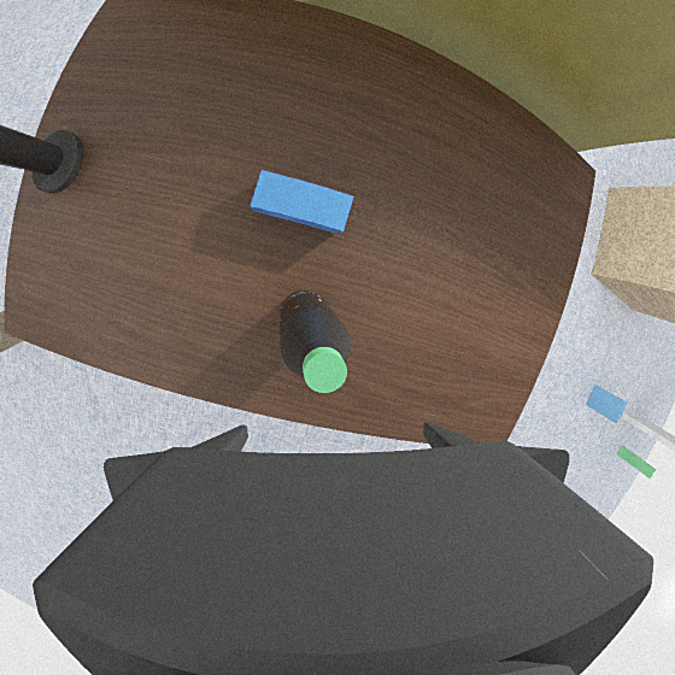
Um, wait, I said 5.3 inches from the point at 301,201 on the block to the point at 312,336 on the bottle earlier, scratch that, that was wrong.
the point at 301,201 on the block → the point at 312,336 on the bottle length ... 6.4 inches
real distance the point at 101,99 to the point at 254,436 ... 50.4 inches
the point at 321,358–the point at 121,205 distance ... 13.4 inches
